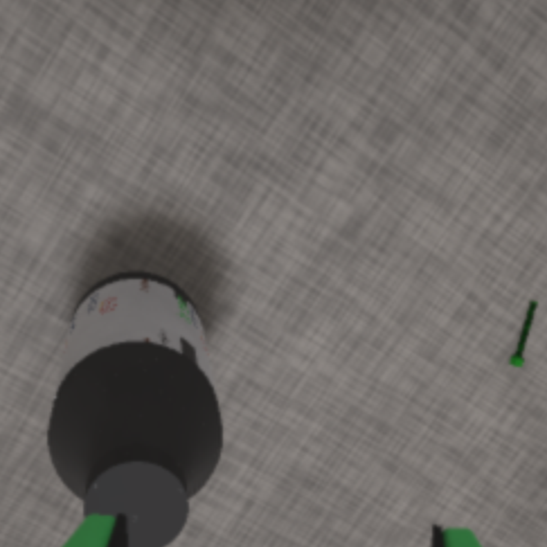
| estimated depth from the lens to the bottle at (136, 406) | 31.5 cm |
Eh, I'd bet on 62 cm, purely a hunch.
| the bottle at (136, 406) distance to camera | 31.5 cm |
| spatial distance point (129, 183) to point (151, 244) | 2.8 cm |
